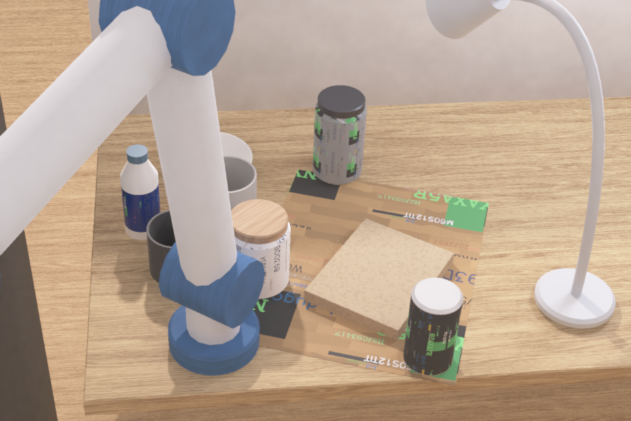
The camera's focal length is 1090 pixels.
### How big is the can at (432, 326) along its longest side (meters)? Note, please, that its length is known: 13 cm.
0.13 metres

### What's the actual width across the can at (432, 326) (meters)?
0.06 metres

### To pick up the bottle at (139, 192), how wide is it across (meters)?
0.05 metres

